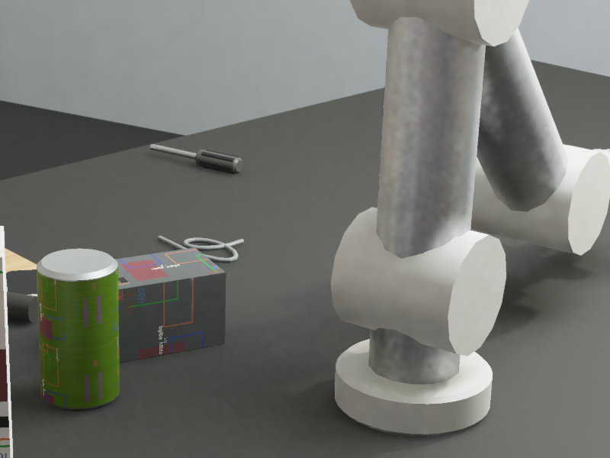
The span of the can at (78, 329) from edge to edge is 6.4cm.
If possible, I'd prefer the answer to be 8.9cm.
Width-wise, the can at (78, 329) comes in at 6.4cm.
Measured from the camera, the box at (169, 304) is 130.8cm away.
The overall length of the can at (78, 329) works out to 13.3cm.
